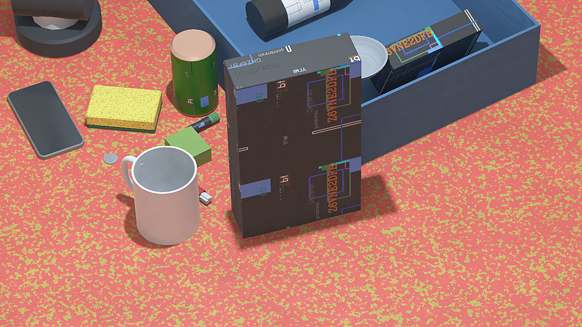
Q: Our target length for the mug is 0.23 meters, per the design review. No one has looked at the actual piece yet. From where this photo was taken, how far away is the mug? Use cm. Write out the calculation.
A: Real size ≈ 13.9 cm
Endpoints: (152, 147), (180, 242)
Apparent size = √((180 − 152)² + (242 − 147)²) = 99 px
Focal length ≈ 2300 px
Depth = focal length × real size ÷ apparent size = 2300 × 13.9 ÷ 99 = 322.9 cm
